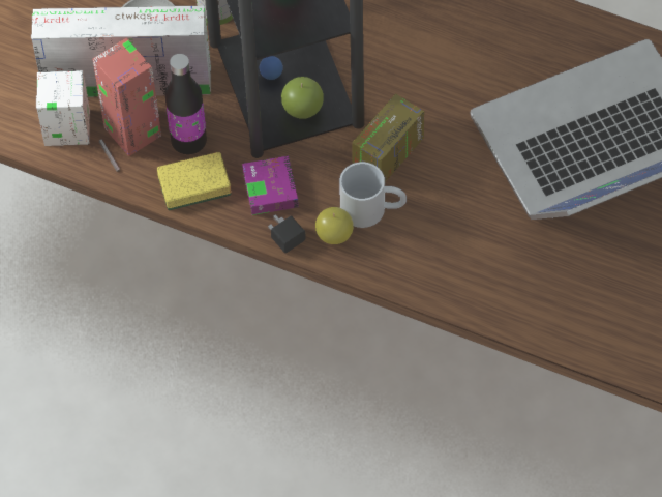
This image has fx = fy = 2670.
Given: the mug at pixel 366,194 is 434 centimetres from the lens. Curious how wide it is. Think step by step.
Depth = 434.0 cm (from the question)
Endpoints: (343, 208), (384, 179)
Span in the image = sqrt((384 - 343)^2 + (208 - 179)^2) = 50 px
Real span = depth * span in the image / focal length = 434.0 * 50 / 2670 = 8.1 cm
